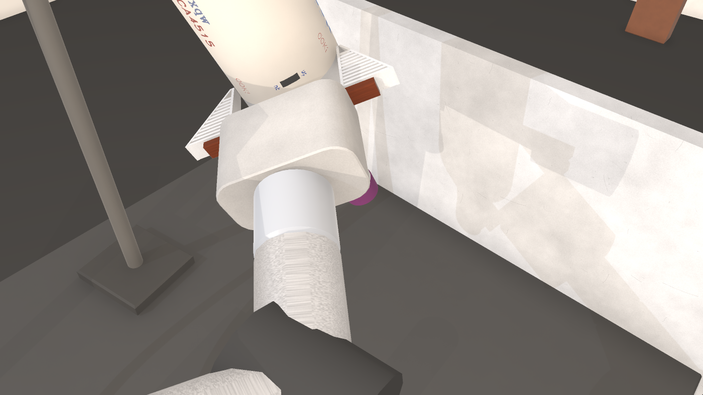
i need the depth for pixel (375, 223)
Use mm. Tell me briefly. Approximately 643 mm.
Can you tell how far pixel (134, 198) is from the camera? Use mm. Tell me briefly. 1611 mm.
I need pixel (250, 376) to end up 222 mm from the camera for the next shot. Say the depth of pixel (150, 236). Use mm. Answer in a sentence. I'd say 600 mm.
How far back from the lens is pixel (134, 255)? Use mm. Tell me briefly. Close to 557 mm.
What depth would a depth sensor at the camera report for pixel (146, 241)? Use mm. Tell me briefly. Somewhere near 594 mm.
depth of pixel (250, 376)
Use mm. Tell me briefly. Roughly 208 mm.
